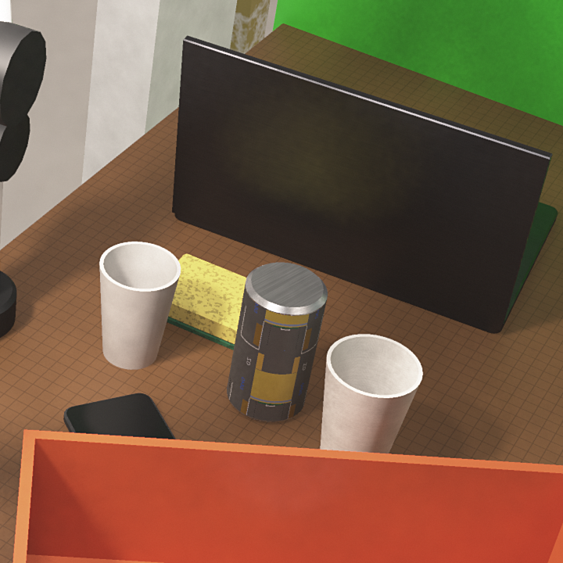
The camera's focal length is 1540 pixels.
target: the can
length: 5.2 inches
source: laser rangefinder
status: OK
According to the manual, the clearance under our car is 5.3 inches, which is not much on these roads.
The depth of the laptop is 53.1 inches.
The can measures 2.5 inches across.
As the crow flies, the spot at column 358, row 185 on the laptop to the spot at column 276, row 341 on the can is 8.2 inches.
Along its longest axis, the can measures 5.2 inches.
